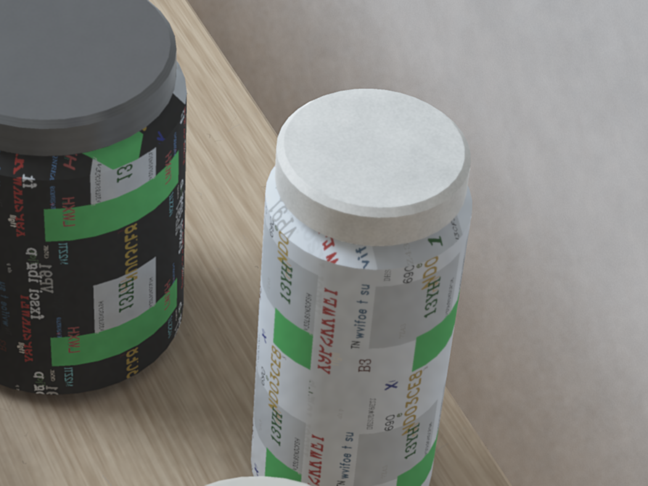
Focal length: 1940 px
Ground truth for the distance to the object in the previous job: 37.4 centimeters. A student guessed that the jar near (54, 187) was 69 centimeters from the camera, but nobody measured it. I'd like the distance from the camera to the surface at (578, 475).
Roughly 103.3 centimeters.
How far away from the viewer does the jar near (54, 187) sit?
It's roughly 60.6 centimeters from the lens.
